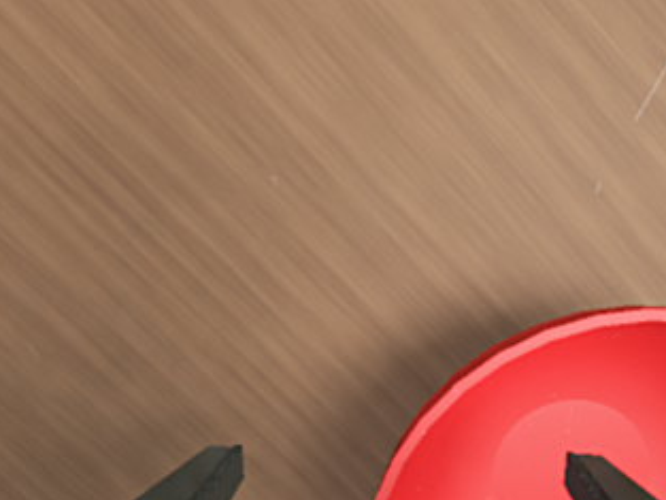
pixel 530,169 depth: 17.7 cm
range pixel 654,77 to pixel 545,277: 8 cm
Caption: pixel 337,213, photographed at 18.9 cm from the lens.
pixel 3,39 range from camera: 20.1 cm
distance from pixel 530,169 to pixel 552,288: 4.6 cm
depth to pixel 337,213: 18.9 cm
